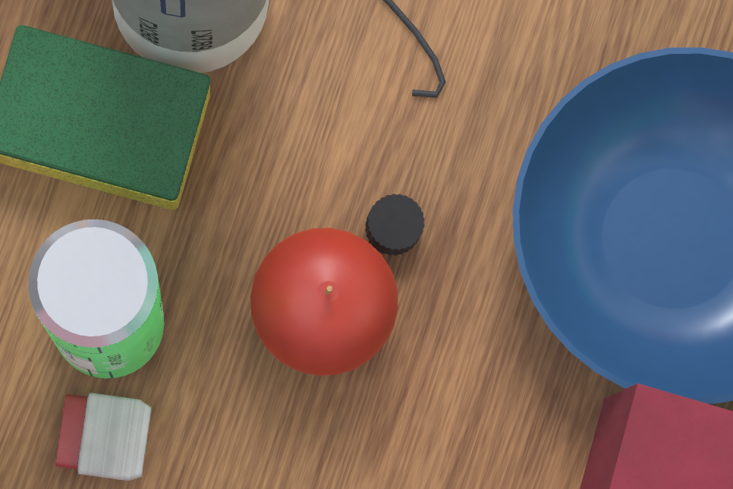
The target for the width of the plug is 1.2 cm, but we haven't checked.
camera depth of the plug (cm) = 91.8
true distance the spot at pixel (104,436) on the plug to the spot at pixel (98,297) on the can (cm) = 13.1
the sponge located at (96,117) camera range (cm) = 92.1
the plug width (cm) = 4.1
